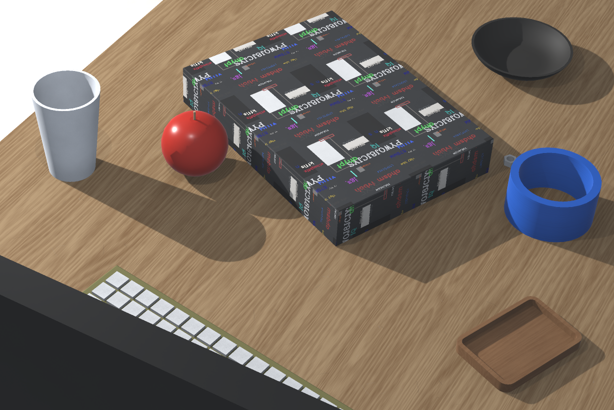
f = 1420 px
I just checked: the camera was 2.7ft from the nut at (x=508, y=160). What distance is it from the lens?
2.7ft.
